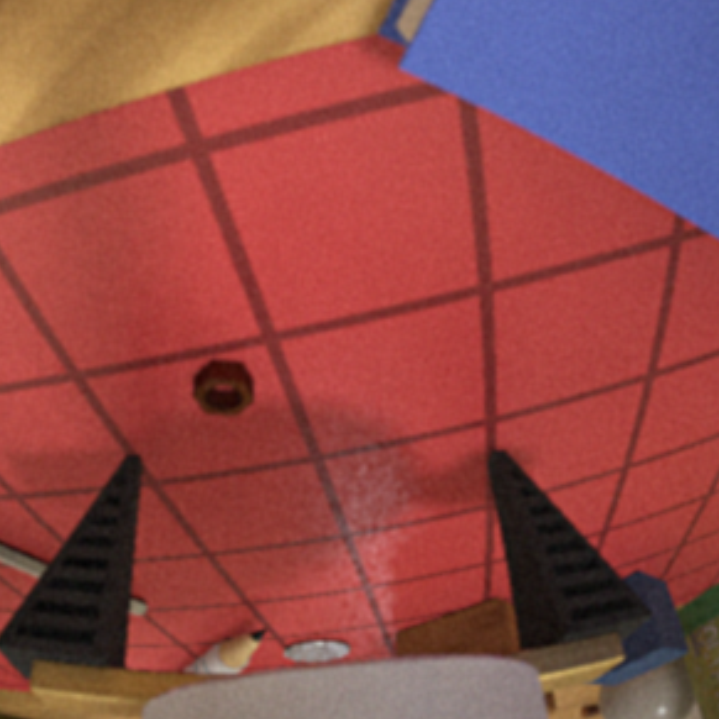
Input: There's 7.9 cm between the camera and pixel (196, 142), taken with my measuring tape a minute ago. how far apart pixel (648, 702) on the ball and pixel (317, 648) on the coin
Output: 18.4 cm
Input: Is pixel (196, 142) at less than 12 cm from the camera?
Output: yes
